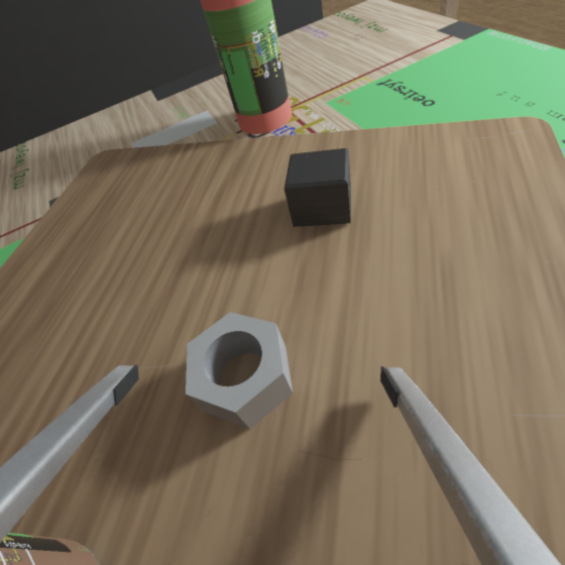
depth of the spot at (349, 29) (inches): 15
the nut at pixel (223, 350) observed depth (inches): 6.3
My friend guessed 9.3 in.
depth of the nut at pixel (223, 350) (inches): 6.3
